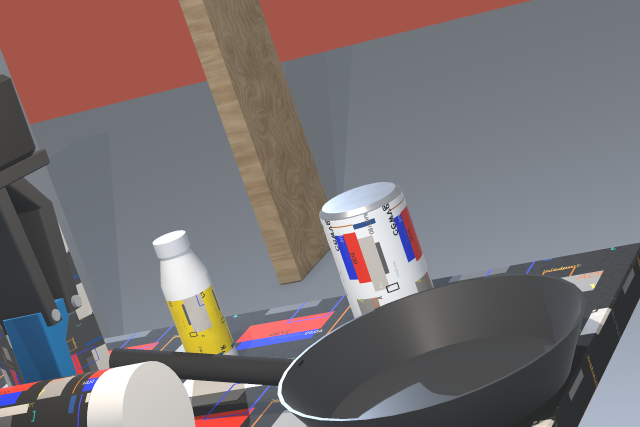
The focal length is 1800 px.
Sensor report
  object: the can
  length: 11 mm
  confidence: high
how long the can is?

About 11 cm, going by the photo. Is 11 mm a typo?

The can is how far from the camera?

151 cm, roughly.

